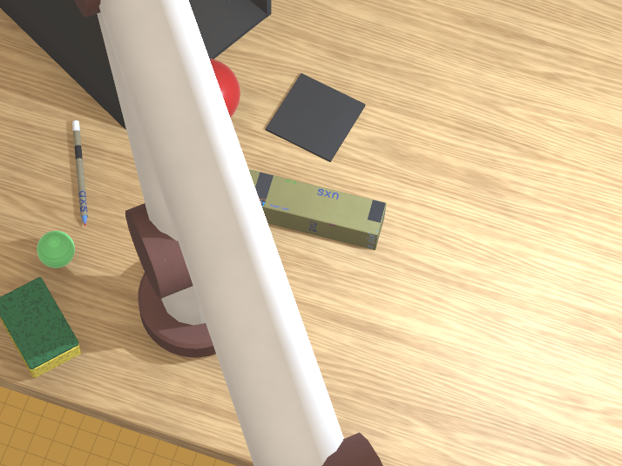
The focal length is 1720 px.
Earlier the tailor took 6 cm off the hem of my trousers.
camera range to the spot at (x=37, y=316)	192 cm
